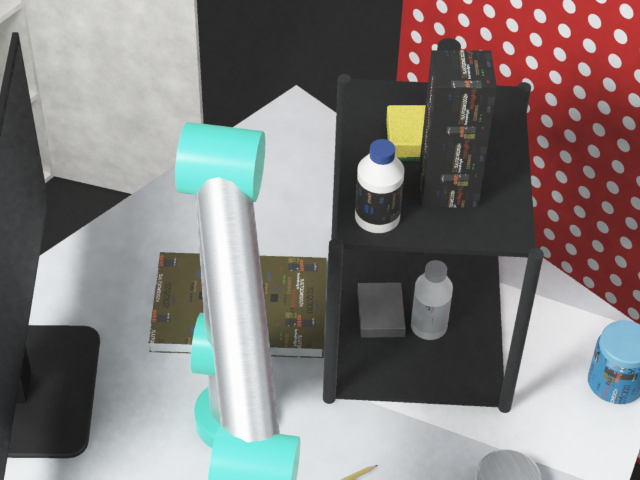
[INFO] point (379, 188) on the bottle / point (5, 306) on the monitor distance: 0.5 m.
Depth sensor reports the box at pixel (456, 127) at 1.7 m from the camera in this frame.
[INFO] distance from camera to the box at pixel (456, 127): 1.7 m.
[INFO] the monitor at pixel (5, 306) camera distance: 1.8 m.
